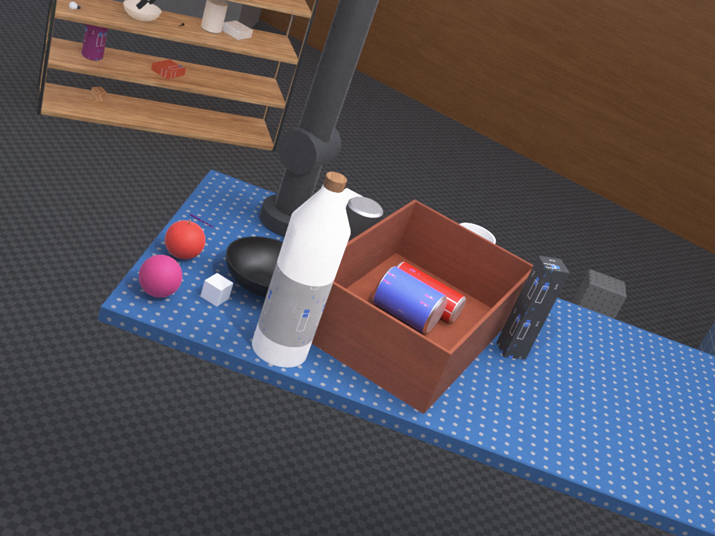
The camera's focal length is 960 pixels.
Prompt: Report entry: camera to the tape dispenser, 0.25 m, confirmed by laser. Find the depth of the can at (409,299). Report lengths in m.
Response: 1.6

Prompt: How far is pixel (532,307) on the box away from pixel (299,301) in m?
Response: 0.43

